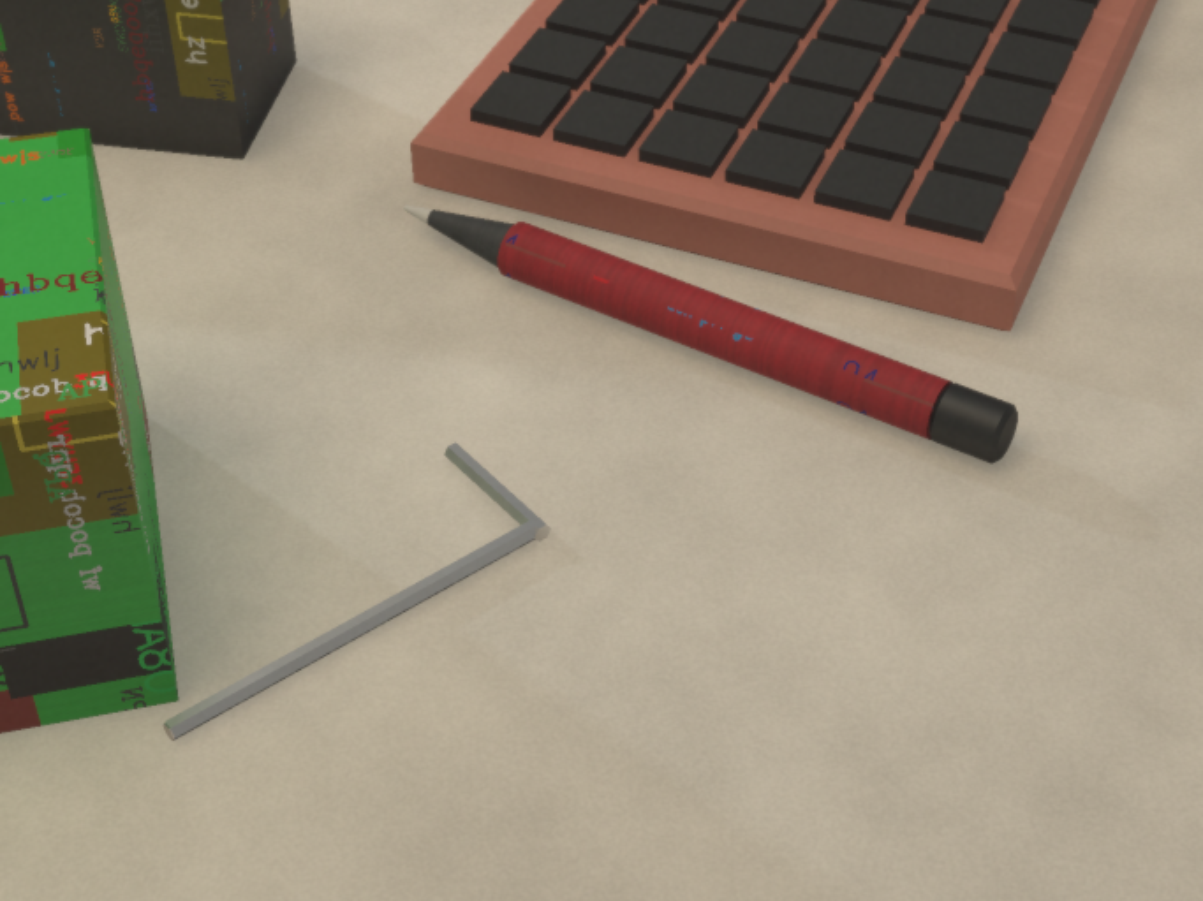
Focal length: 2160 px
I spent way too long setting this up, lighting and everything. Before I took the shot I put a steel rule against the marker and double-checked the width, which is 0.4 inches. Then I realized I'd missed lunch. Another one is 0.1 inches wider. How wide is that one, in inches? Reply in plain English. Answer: That comes to 0.5 inches.
